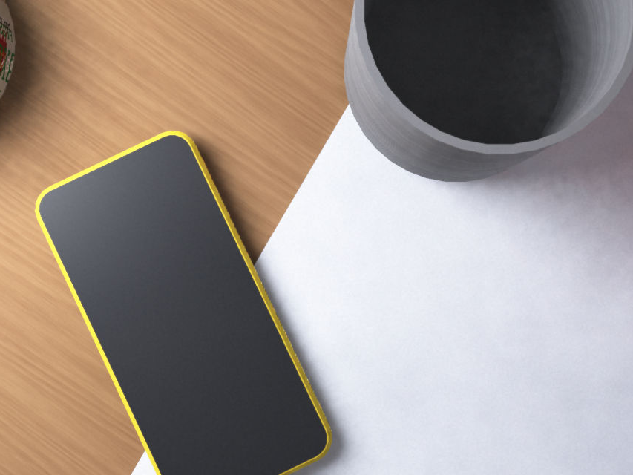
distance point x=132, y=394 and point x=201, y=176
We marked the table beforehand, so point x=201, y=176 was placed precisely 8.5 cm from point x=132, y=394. 8.5 cm
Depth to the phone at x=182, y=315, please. About 31.7 cm
